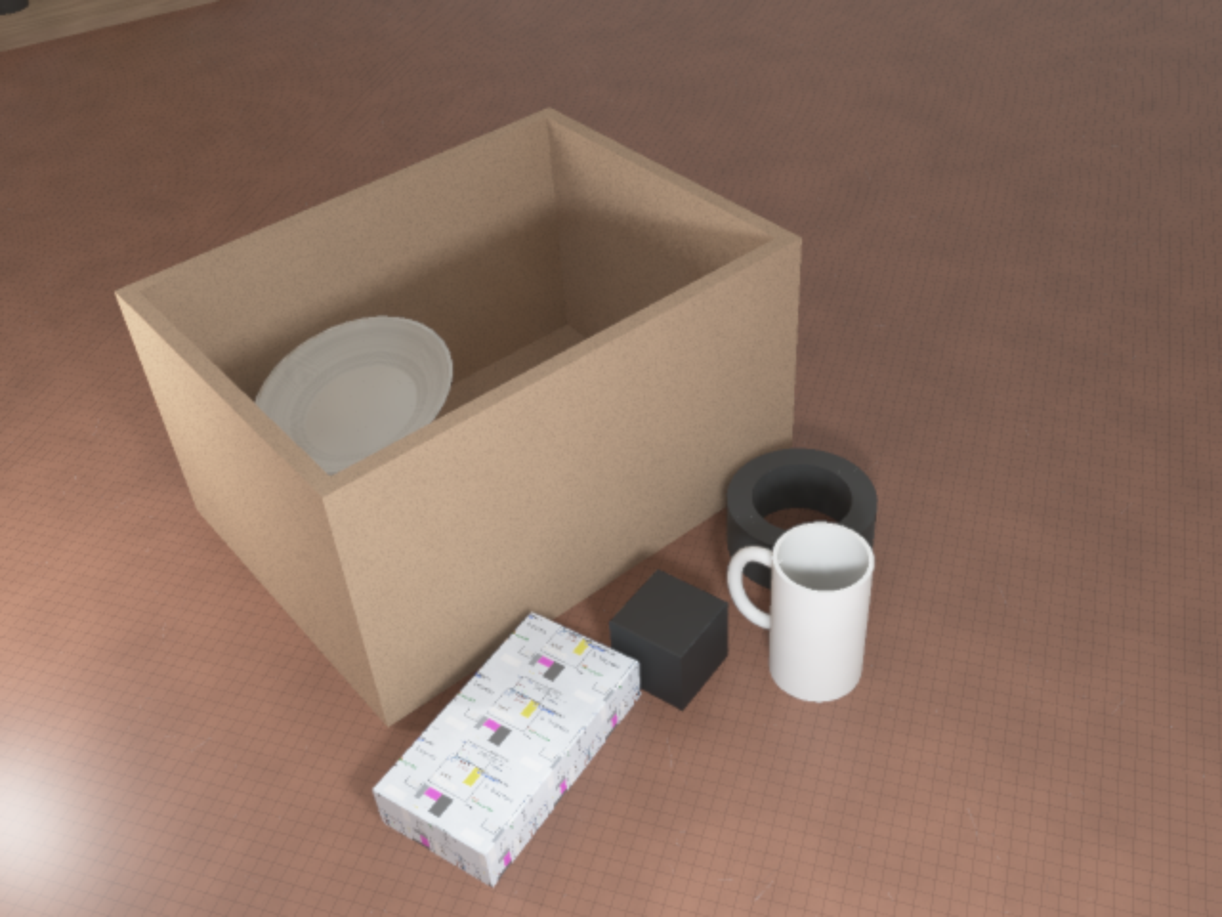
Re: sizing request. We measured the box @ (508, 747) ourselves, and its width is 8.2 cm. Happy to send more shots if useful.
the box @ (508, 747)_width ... 8.2 cm
